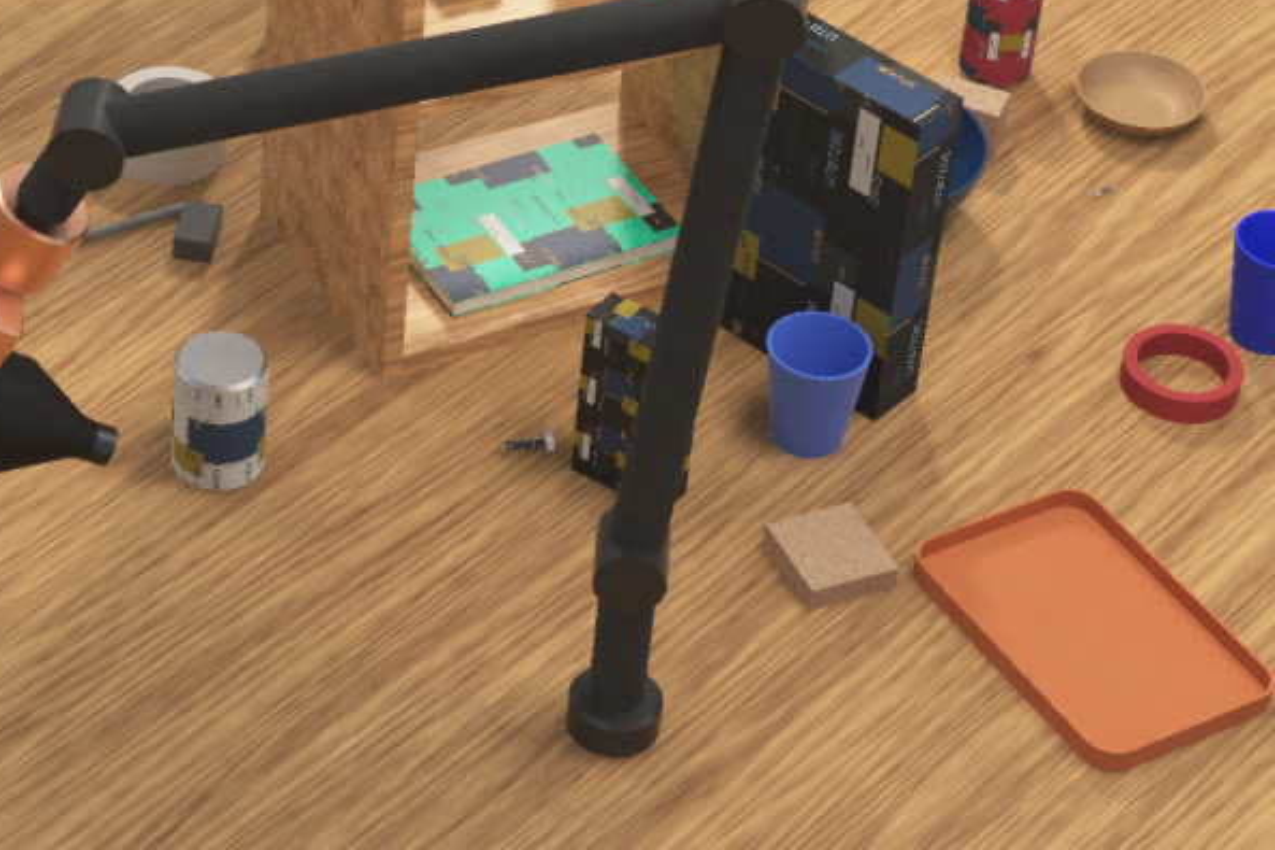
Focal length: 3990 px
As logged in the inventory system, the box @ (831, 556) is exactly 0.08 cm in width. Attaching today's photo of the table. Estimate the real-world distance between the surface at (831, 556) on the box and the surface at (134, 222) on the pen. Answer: 0.69 m
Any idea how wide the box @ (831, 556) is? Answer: That 0.08 cm doesn't fit this picture. I'd estimate 0.08 m.
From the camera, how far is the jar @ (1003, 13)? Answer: 3.56 m
